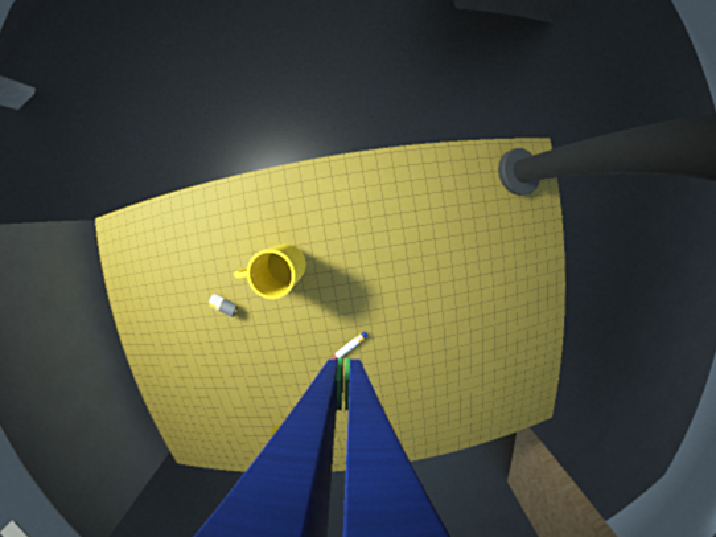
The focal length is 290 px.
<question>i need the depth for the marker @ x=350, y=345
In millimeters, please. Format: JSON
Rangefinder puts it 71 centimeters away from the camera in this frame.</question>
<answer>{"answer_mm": 710}</answer>
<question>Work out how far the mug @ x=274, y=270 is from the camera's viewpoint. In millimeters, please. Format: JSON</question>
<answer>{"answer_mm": 686}</answer>
